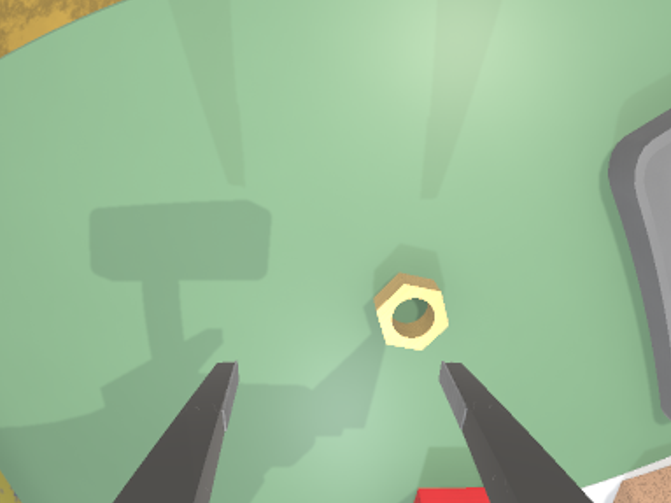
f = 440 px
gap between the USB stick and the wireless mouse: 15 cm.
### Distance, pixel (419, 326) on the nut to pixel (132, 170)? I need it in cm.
Close to 13.2 centimeters.

